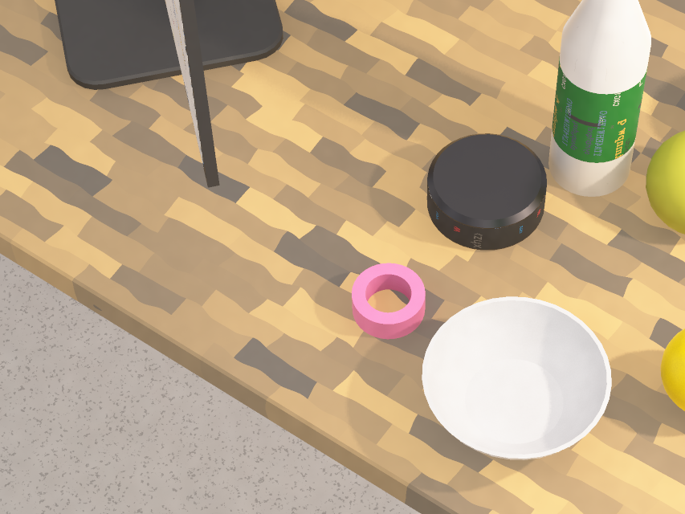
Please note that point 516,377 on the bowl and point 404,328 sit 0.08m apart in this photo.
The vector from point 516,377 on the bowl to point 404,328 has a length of 0.08m.
